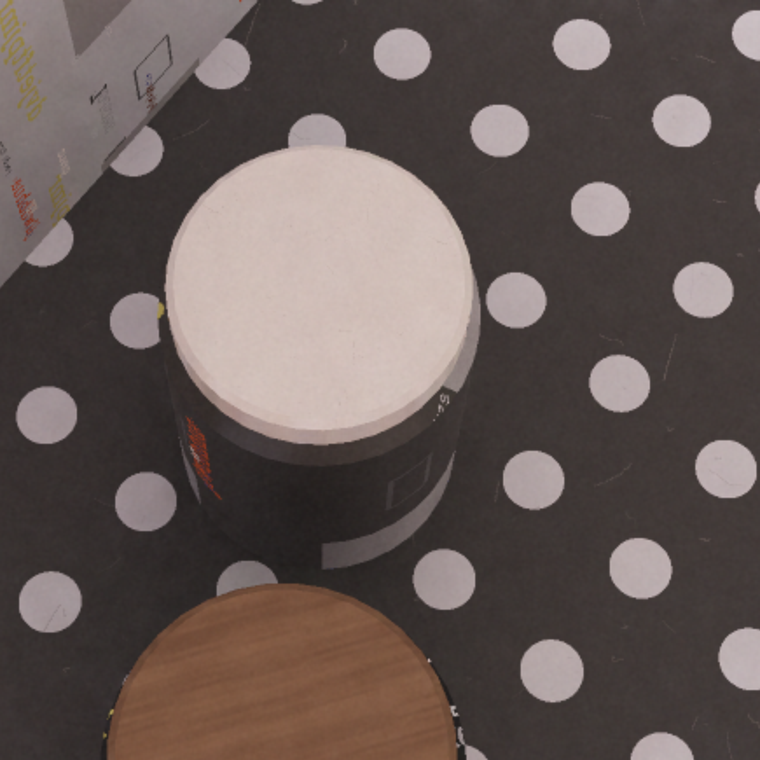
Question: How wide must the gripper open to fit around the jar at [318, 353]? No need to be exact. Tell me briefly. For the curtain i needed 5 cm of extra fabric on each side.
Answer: For the jar at [318, 353], the width is 8 cm.

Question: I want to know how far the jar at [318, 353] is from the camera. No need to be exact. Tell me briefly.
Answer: The range from the camera to the jar at [318, 353] is 49 cm.

